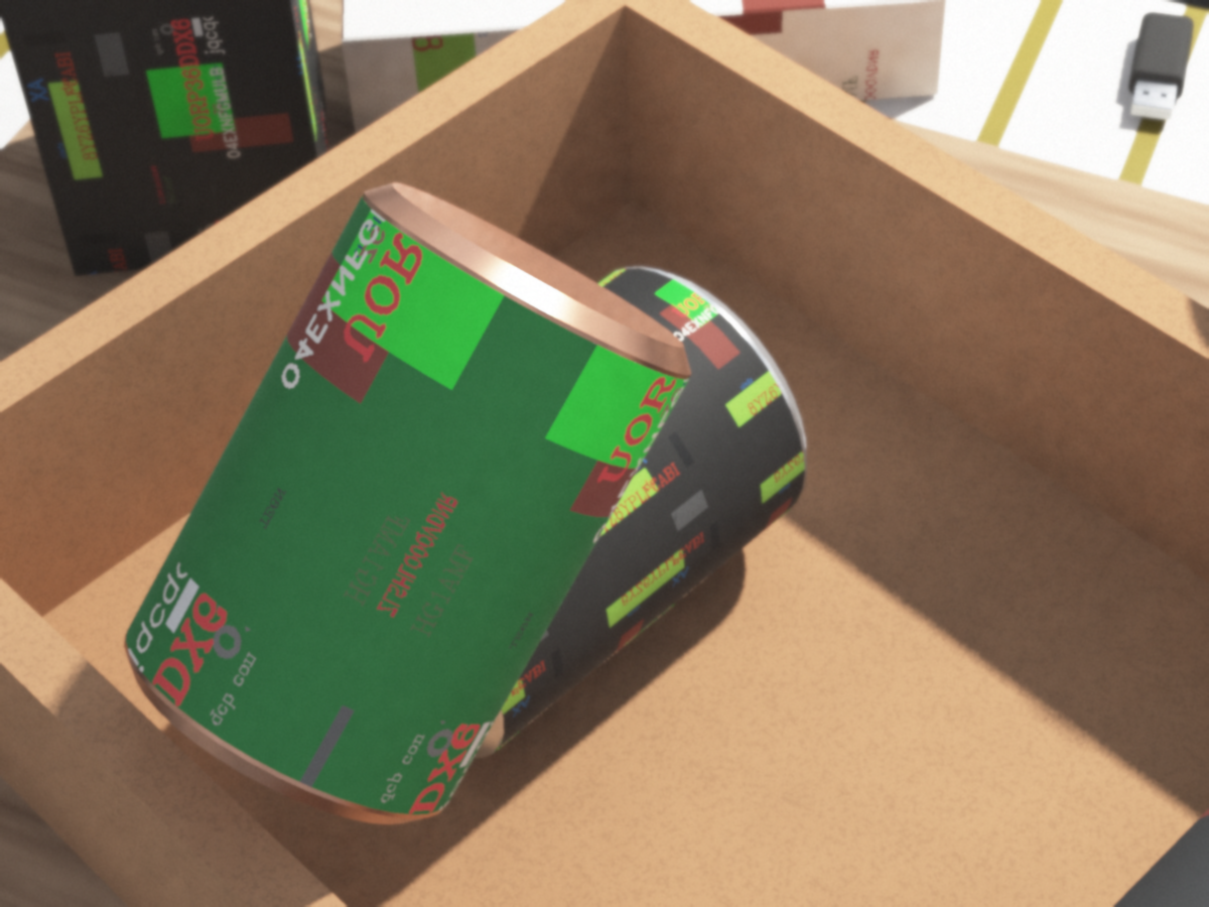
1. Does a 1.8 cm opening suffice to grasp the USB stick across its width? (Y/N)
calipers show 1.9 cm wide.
N
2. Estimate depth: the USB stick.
roughly 84.3 cm
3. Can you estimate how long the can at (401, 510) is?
roughly 14.2 cm
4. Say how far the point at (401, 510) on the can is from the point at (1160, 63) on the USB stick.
roughly 43.3 cm
